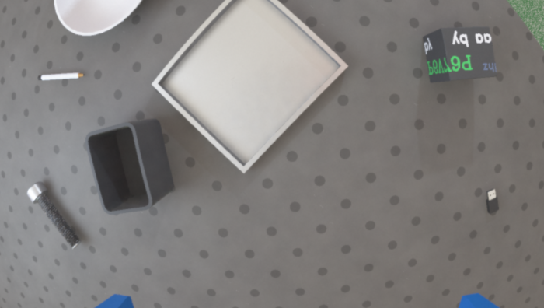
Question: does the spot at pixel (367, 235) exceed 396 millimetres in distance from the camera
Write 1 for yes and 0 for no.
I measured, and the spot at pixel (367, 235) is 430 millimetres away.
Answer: 1

